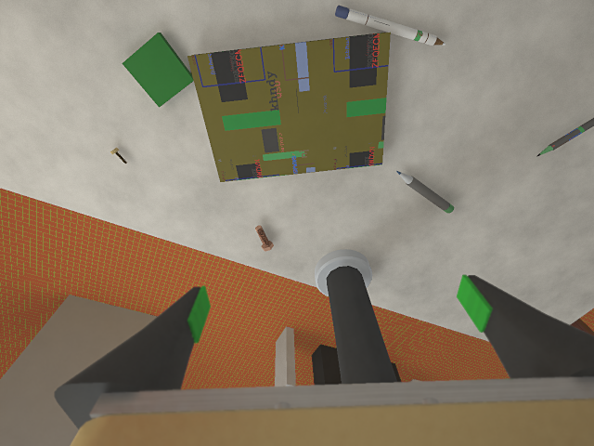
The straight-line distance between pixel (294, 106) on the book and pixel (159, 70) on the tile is 0.145 m.
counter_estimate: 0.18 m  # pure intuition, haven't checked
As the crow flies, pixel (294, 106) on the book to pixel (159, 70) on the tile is 0.145 m.
